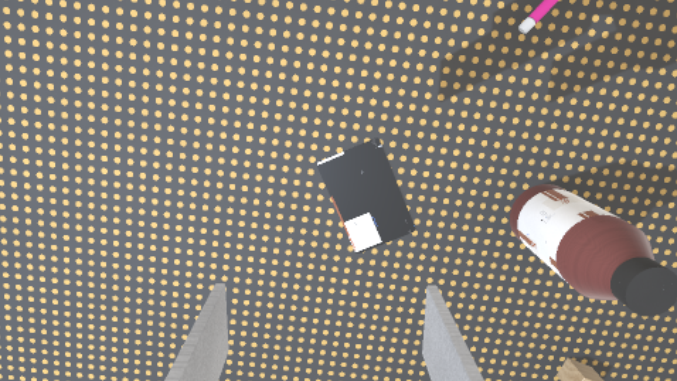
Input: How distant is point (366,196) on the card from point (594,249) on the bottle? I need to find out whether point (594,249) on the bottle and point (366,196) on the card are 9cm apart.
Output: around 16cm
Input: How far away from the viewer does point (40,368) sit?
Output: around 38.8cm
